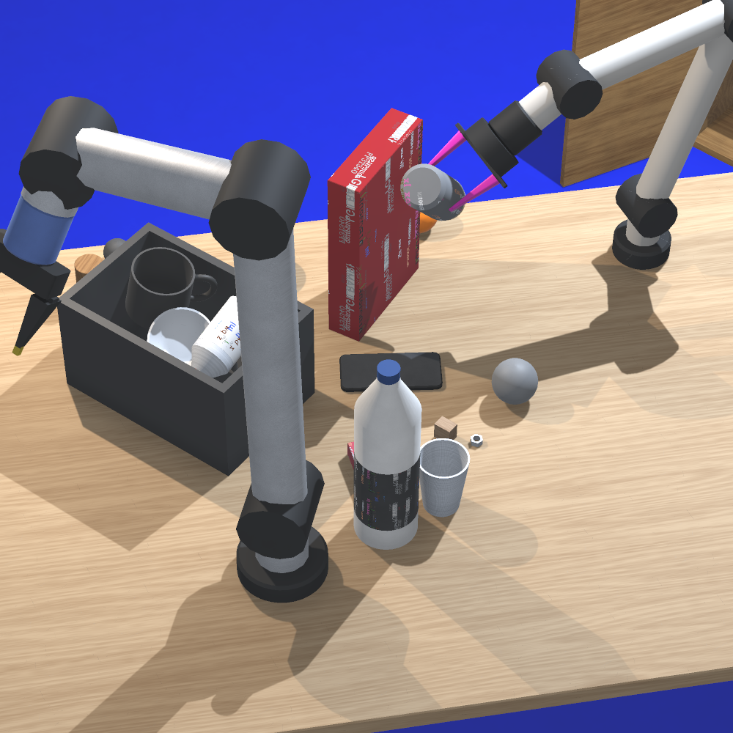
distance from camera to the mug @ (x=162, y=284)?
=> About 3.28 meters.
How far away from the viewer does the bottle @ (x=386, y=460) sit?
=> About 2.97 meters.
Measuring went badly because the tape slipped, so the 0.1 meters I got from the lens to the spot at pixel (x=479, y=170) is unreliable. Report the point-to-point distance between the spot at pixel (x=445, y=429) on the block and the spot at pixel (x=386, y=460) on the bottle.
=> About 0.27 meters.
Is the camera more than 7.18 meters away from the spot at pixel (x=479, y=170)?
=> Nope.
